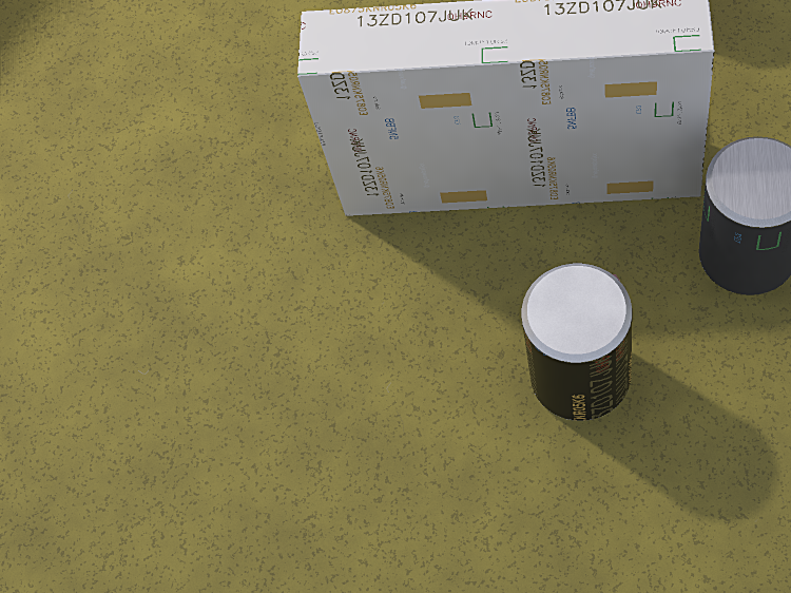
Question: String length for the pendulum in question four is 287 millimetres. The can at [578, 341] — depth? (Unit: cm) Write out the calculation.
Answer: Actual size ≈ 7.1 cm
Edges: (525, 342), (631, 342)
Size in the image = 631 - 525 = 106 px
Focal length ≈ 1400 px
Depth = focal length · actual size / size in the image = 1400 · 7.1 / 106 = 93.8 cm
